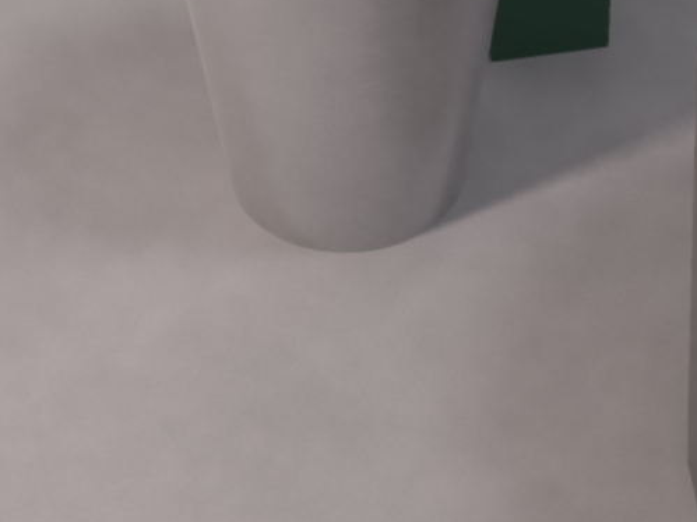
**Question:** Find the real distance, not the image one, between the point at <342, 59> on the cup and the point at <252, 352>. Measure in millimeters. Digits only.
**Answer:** 84

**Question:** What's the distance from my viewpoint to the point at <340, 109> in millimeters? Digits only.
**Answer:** 924

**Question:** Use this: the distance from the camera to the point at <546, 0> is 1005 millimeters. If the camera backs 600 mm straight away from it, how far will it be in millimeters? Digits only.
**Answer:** 1605

